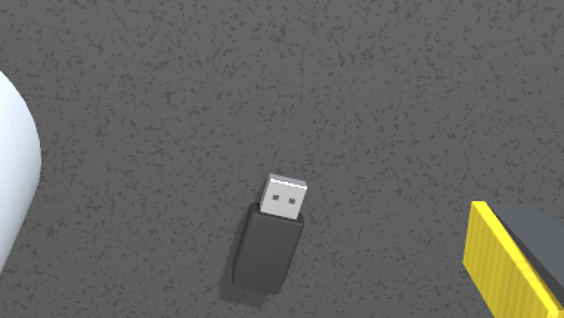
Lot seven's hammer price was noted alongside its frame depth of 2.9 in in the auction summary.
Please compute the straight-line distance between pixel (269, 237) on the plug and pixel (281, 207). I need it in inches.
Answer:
0.4 in
